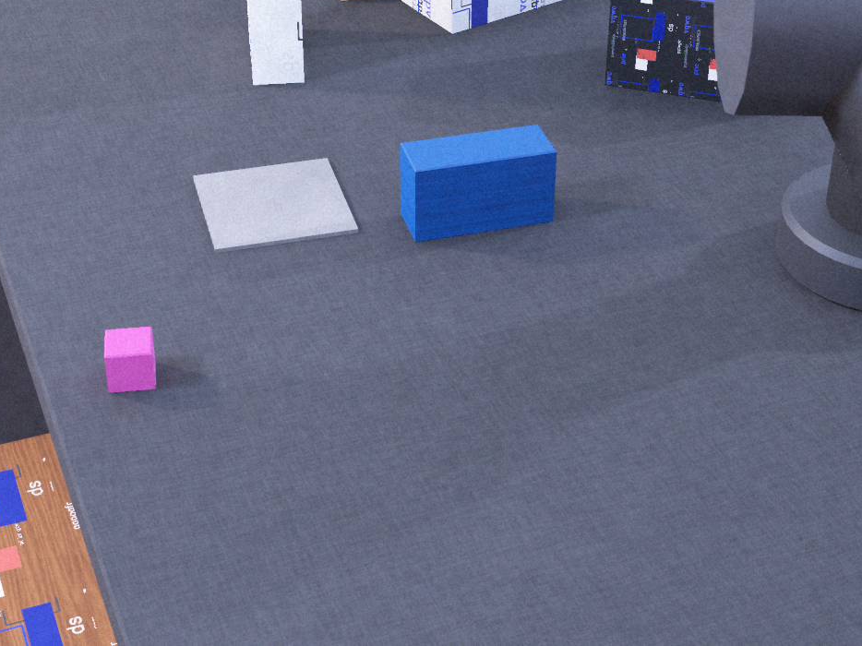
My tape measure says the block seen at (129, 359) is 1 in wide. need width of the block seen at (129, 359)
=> 1 in.
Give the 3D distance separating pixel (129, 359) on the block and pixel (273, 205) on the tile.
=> 7.5 in.
